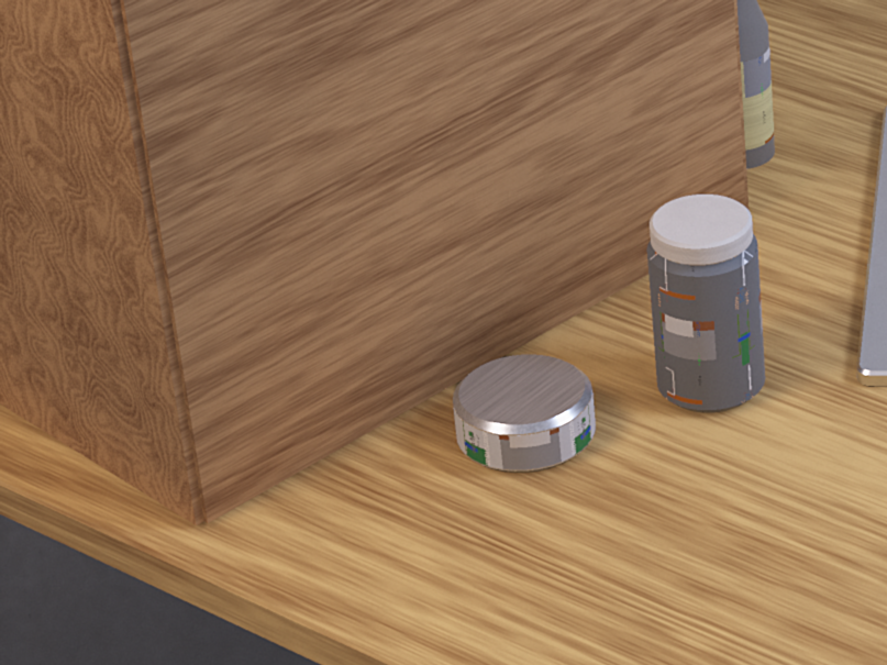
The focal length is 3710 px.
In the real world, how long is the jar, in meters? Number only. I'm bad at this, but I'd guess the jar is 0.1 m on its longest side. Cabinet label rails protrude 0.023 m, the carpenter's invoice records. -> 0.13
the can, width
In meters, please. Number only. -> 0.08
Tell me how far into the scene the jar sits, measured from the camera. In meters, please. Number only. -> 2.23
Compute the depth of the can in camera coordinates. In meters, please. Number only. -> 2.23
